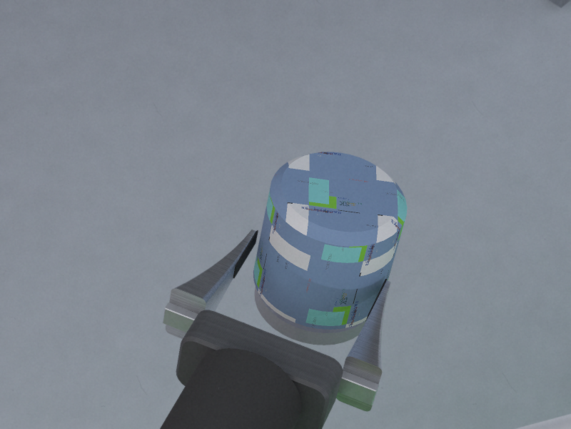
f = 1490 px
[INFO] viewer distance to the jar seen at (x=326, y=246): 87.5cm.
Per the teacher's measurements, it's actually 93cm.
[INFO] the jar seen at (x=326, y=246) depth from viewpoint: 93cm.
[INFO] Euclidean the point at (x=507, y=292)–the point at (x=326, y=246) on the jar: 139.6cm.
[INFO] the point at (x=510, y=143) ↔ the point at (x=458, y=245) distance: 23.4cm.
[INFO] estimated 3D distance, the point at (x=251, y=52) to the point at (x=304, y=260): 168.4cm.
